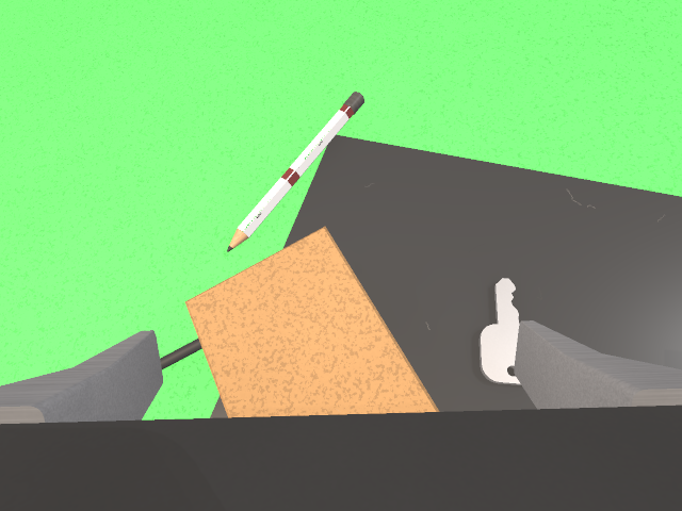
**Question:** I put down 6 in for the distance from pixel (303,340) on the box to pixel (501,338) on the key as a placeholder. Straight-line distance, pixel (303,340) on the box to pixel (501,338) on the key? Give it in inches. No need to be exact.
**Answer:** 4

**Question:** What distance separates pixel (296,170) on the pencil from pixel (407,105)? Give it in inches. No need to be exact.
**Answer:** 3

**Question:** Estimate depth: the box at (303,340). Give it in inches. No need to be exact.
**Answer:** 4

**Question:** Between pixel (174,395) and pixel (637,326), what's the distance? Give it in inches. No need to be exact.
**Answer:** 7

